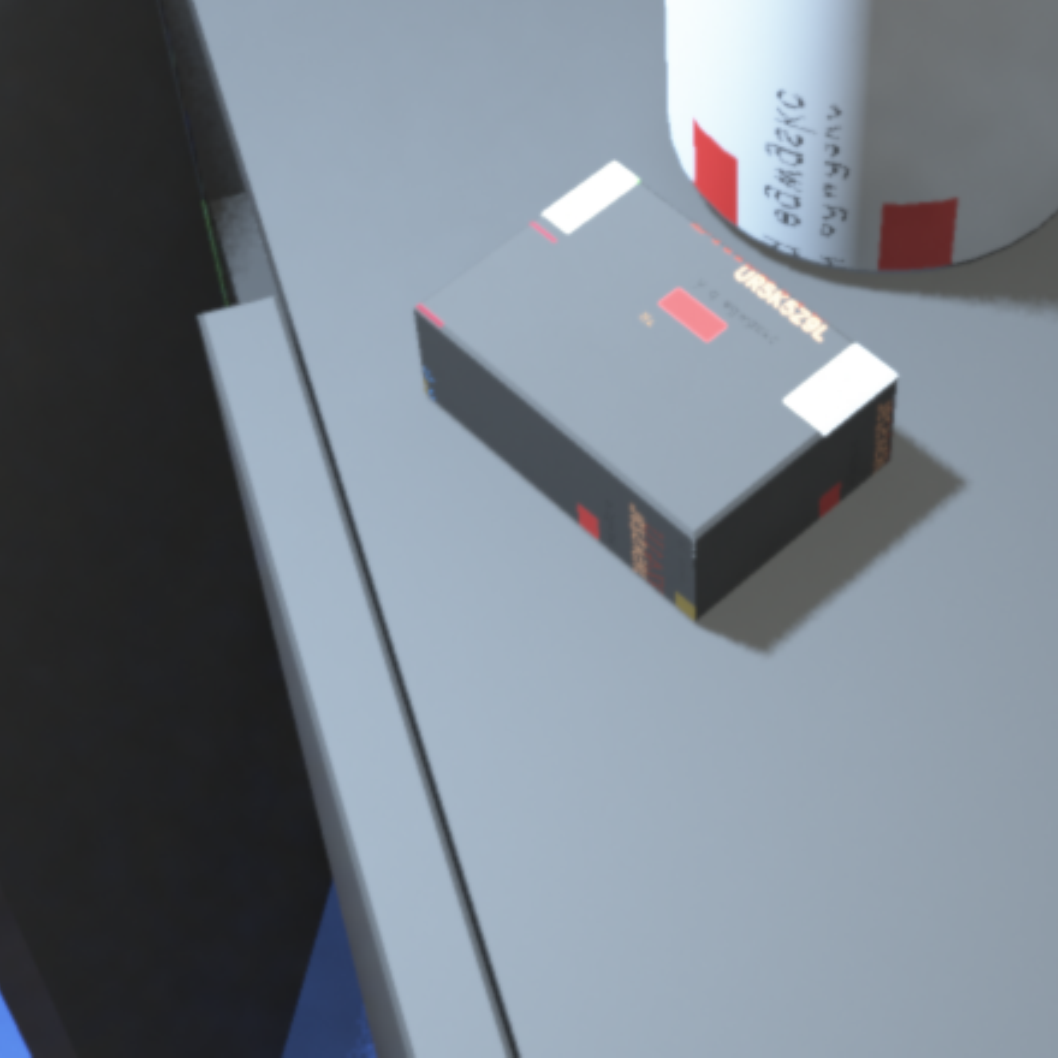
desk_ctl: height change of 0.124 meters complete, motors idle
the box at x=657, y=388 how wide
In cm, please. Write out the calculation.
Depth: about 42.9 cm
Edges: (499, 246), (818, 517)
Apparent span = sqrt((818 - 499)^2 + (517 - 246)^2) = 419 px
Focal length: about 2740 px
Real span = depth * apparent span / focal length = 42.9 * 419 / 2740 = 6.6 cm
